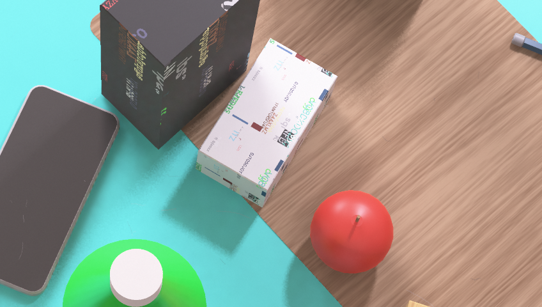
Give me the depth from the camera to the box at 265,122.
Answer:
1.28 m
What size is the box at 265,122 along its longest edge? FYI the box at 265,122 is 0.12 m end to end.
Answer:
0.12 m
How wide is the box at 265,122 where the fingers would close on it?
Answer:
0.07 m
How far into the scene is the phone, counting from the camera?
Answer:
1.33 m
